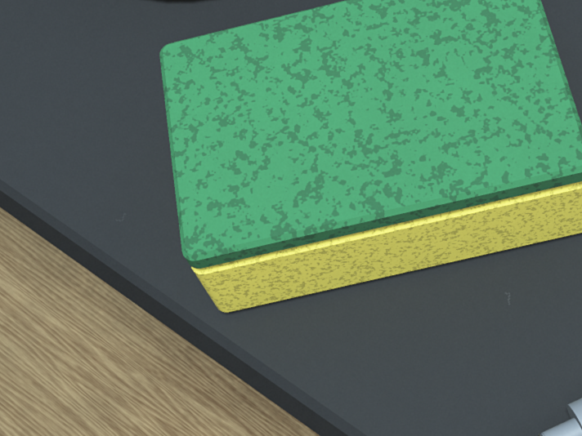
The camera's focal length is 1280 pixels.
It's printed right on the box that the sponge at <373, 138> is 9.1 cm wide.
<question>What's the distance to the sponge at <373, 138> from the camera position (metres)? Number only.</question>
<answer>0.287</answer>
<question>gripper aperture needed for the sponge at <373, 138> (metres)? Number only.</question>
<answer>0.091</answer>
